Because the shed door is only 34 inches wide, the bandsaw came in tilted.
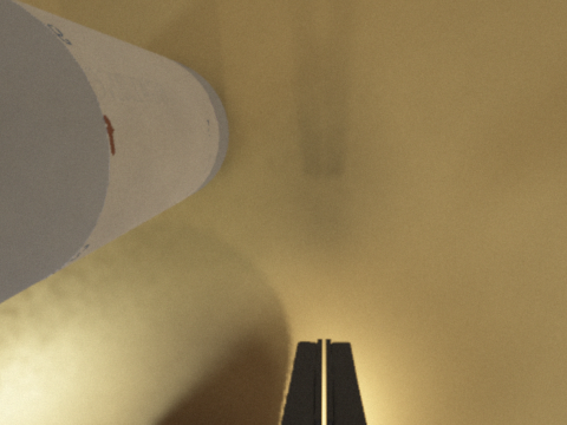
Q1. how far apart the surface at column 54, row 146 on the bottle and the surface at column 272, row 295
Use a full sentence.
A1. Taking depth into account, the surface at column 54, row 146 on the bottle and the surface at column 272, row 295 are 4.7 inches apart.

